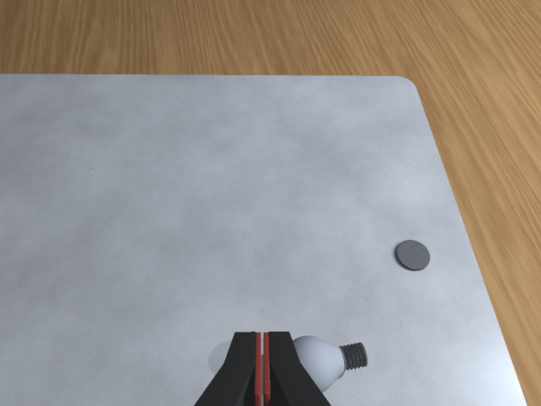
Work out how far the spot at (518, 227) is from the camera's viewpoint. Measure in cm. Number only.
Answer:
29
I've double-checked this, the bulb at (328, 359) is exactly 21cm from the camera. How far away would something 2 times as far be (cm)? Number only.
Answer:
42
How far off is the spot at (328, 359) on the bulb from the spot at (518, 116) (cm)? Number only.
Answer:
25
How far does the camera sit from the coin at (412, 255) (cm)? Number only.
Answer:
27
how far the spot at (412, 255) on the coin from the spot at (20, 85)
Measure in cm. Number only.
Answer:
30
